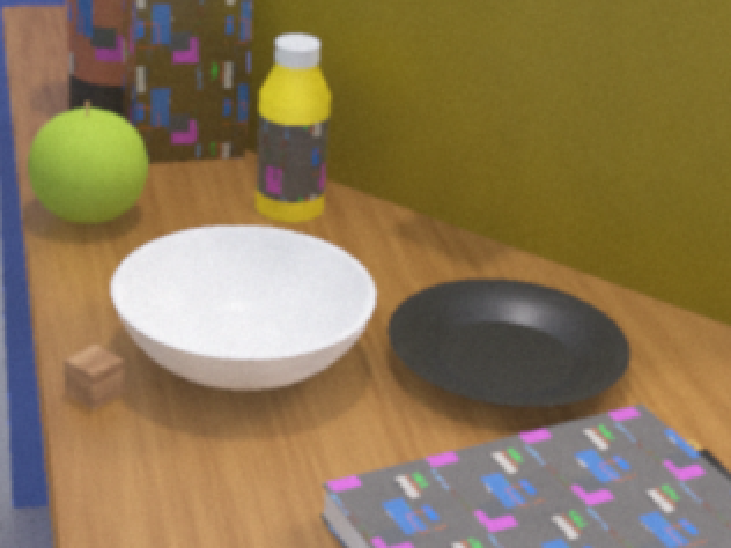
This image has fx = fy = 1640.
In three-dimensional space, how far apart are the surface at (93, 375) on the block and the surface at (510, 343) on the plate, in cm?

26.6 cm.

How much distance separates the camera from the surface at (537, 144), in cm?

111 cm.

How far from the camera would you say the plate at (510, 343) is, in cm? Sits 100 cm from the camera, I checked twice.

100 cm.

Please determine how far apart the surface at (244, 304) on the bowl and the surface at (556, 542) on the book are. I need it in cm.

28.5 cm.

